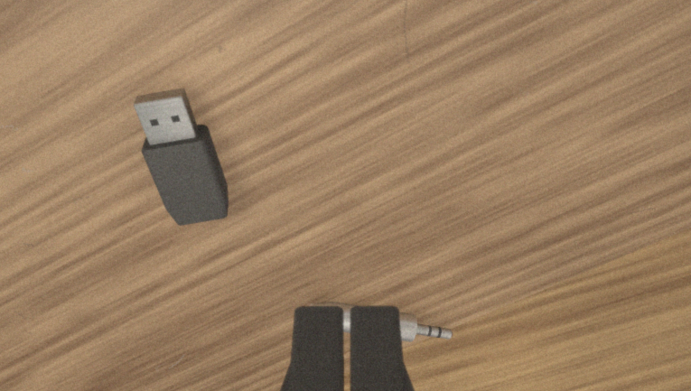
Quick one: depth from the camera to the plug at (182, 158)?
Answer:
Looks like 0.164 meters.
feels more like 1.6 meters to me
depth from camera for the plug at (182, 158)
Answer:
Looks like 0.164 meters.
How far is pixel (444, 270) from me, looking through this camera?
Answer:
0.208 meters.
